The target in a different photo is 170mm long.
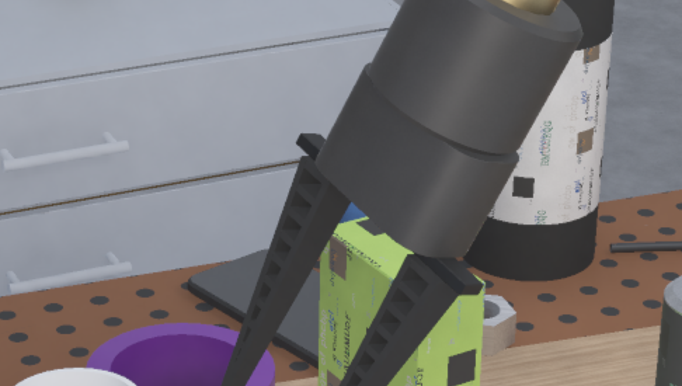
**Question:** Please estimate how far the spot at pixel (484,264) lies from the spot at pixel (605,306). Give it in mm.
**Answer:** 84mm

